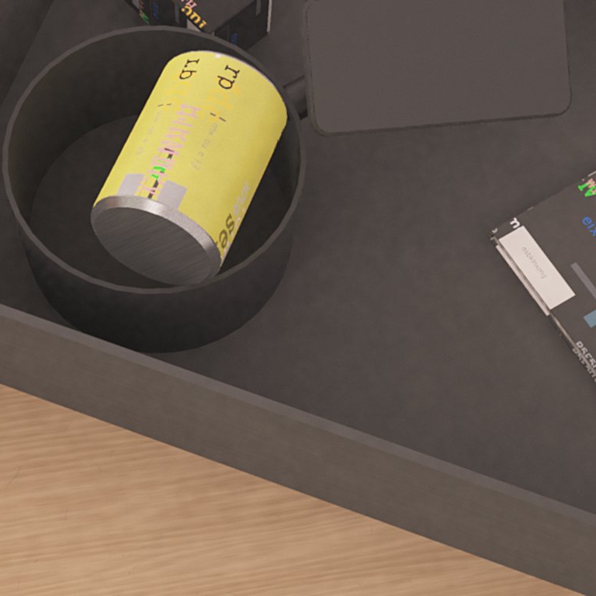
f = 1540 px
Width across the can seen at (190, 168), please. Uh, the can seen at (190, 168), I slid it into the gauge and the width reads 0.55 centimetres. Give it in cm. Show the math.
0.55 centimetres can't be right, so I'll go by the picture.
Depth ≈ 81.5 cm
Endpoints: (129, 136), (252, 197)
Size in pixels = √((252 - 129)² + (197 - 136)²) = 137 px
Real size = depth · size in pixels / focal length = 81.5 · 137 / 1540 = 7.3 cm
